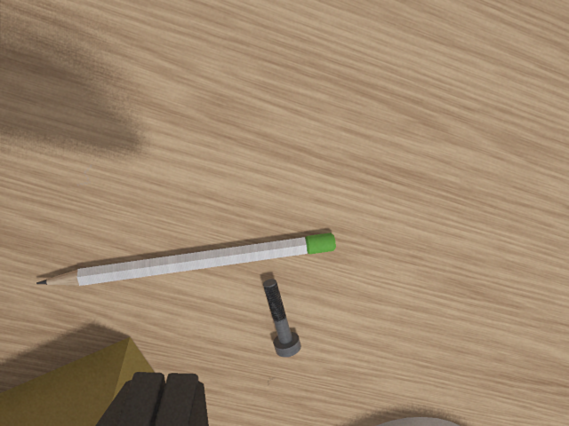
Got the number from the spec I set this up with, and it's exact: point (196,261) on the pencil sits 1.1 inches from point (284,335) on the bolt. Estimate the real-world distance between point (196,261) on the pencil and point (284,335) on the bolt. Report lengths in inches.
1.1 inches

